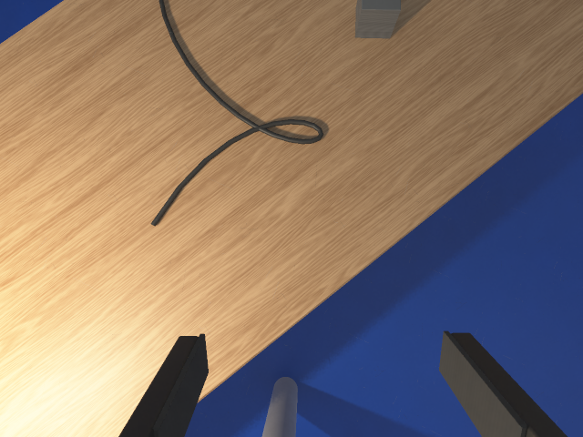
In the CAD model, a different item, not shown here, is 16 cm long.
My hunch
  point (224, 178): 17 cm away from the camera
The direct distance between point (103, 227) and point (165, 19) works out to 27.8 cm.
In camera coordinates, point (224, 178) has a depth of 36.1 cm.
